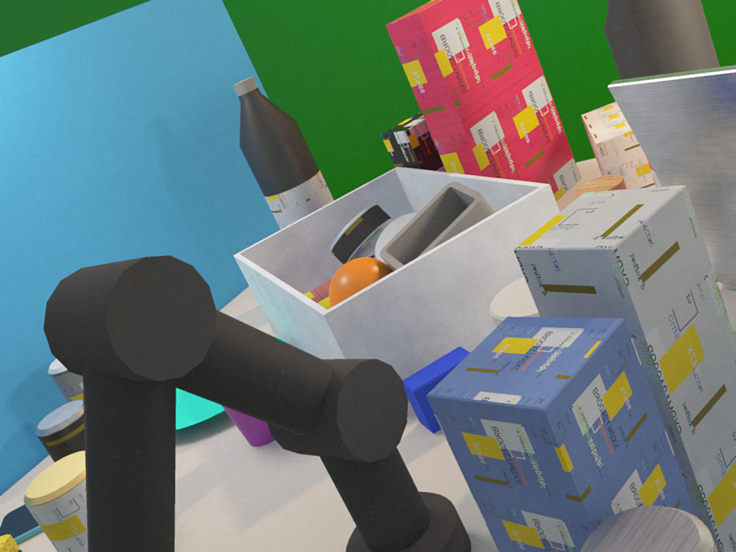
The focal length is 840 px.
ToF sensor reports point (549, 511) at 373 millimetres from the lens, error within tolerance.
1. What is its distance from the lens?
373 millimetres
